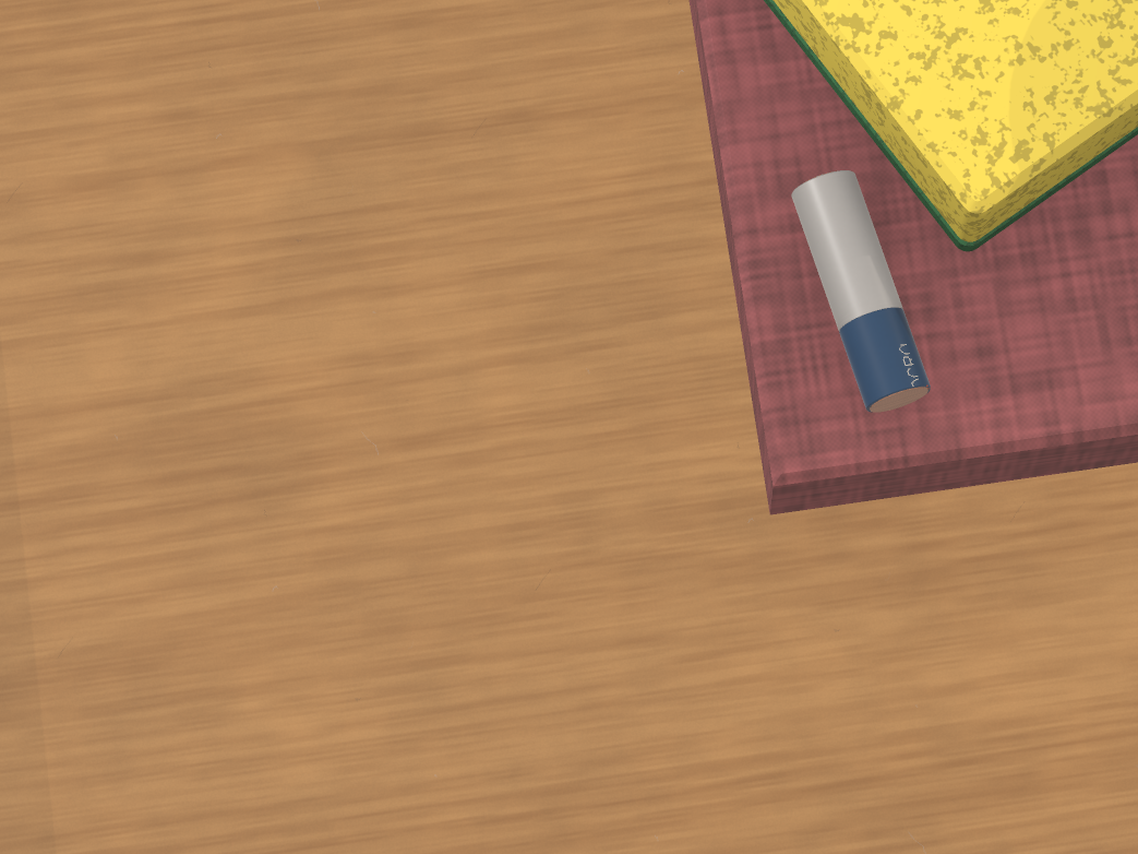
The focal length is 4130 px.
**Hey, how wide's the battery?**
14 millimeters

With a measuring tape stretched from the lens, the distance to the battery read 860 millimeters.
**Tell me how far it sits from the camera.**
860 millimeters

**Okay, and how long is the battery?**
52 millimeters

